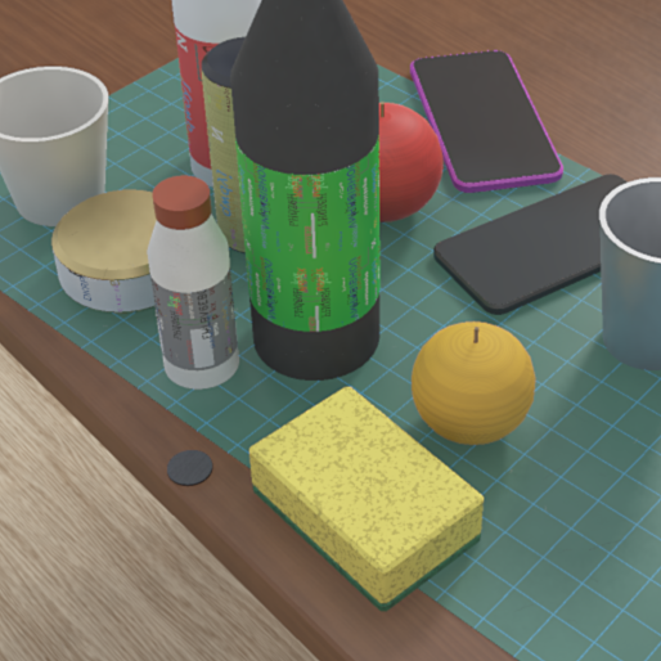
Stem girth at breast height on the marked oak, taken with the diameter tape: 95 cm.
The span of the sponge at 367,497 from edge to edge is 7.5 cm.
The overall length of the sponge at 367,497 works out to 11.1 cm.
